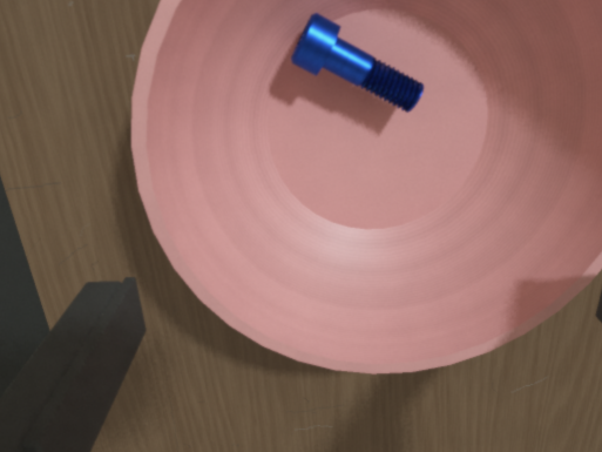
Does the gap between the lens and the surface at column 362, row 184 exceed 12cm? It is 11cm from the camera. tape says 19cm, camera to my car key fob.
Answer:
no
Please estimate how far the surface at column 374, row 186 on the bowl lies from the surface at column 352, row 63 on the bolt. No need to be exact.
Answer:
~3cm
